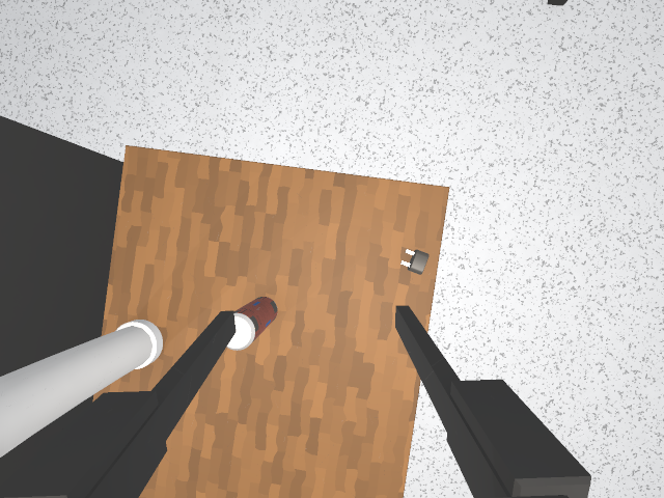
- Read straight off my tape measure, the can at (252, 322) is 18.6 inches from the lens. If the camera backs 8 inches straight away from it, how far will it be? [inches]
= 26.6
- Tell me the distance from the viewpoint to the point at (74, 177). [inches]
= 30.5
